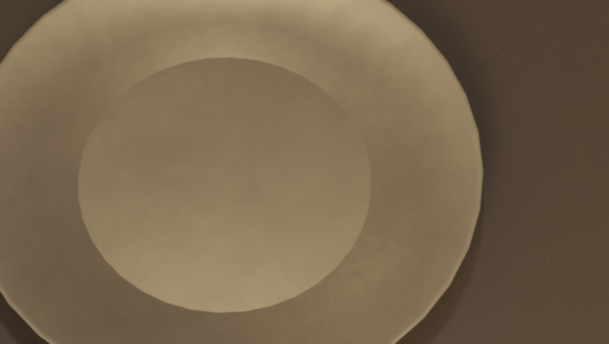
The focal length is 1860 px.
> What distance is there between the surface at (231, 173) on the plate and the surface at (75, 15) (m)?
Approximately 0.122 metres.
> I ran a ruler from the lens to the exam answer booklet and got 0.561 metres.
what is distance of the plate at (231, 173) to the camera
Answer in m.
It's roughly 0.967 metres from the lens.
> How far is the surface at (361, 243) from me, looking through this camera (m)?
About 0.947 metres from the camera.
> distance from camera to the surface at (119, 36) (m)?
It's roughly 0.997 metres from the lens.
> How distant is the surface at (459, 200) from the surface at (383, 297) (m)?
Approximately 0.065 metres.
